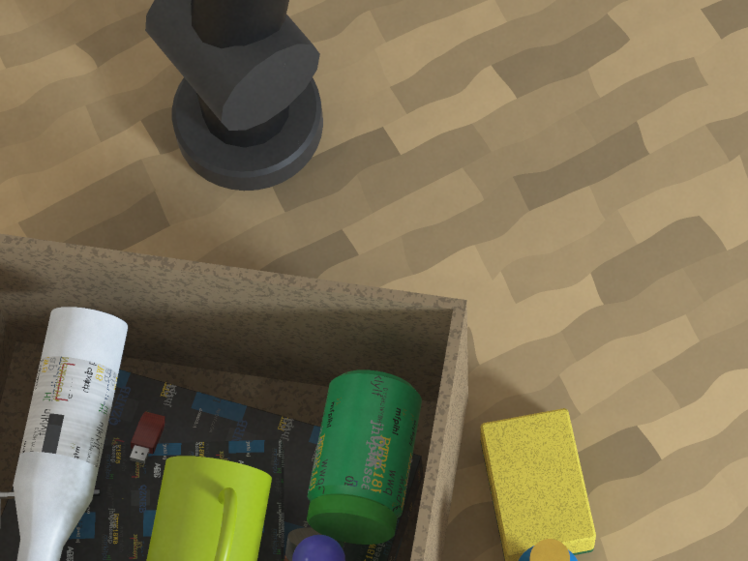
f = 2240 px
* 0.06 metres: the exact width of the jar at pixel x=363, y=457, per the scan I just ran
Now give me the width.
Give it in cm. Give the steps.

True size = 6.0 cm (as stated)
Answer: 6.0 cm
